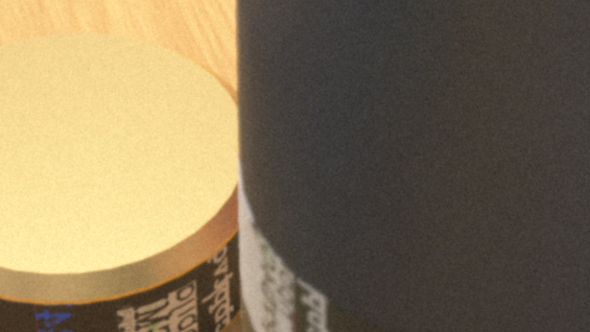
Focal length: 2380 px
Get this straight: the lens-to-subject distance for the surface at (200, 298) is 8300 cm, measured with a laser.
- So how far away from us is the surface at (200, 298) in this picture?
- Roughly 50.9 cm. The 8300 cm figure must have the wrong number or unit.
